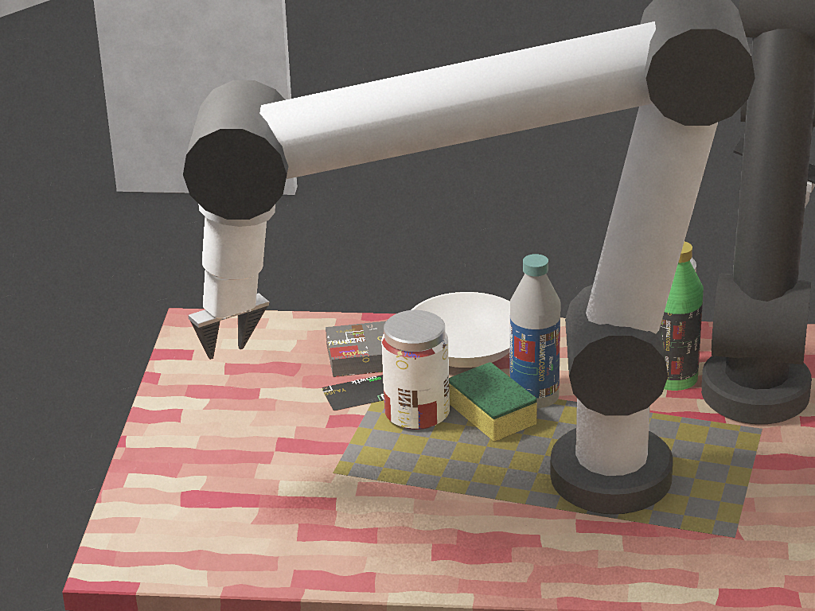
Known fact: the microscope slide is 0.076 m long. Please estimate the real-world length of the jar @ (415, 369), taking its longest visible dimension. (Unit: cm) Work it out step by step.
Depth ≈ 230.1 cm
Edge pixels: (414, 310), (416, 429)
Size in pixels = √((416 - 414)² + (429 - 310)²) = 119 px
Focal length ≈ 1930 px
Physical size = depth · size in pixels / focal length = 230.1 · 119 / 1930 = 14.2 cm
